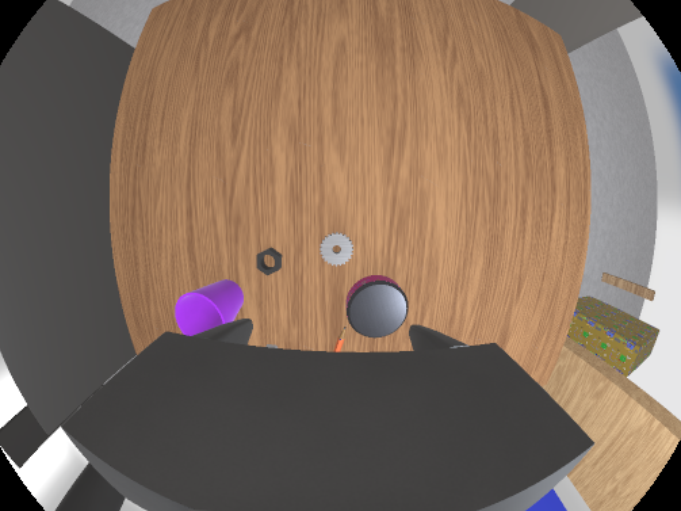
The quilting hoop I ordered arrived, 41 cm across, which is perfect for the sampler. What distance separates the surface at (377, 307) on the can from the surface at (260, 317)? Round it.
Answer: ~18 cm
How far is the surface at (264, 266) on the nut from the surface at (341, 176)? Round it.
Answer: ~16 cm
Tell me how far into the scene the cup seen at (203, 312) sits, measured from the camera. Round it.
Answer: ~30 cm
